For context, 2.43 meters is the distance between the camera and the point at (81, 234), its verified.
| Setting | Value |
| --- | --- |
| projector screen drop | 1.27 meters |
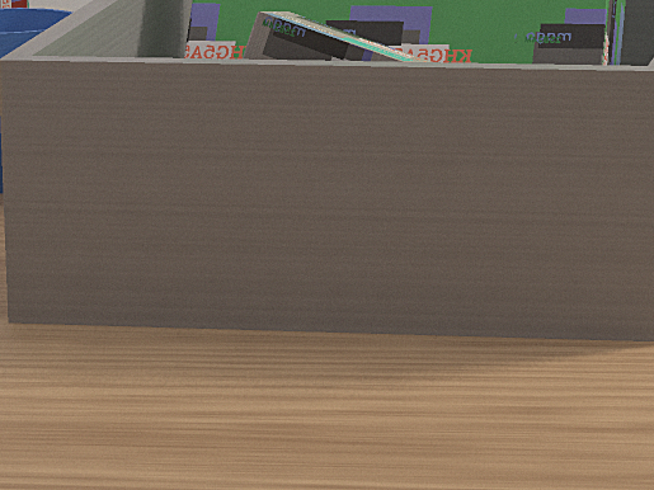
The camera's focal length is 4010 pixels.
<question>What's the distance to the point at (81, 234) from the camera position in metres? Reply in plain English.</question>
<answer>It's 2.43 meters, as stated.</answer>
